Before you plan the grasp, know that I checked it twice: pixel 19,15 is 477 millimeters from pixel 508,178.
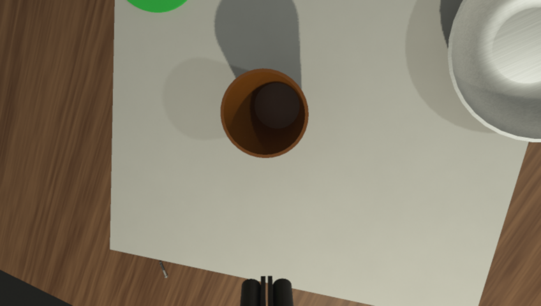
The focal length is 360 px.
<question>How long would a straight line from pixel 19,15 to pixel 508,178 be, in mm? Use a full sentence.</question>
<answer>Measured point to point, pixel 19,15 and pixel 508,178 are 477 millimeters apart.</answer>
